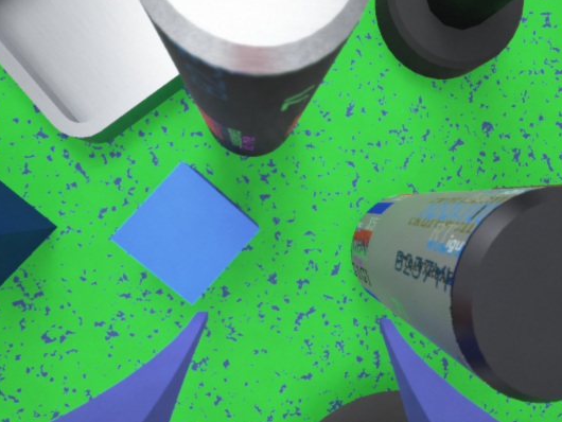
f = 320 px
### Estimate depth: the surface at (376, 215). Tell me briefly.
It's roughly 18.2 centimeters from the lens.

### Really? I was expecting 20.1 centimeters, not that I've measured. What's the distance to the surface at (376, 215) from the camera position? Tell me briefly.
Around 18.2 centimeters.

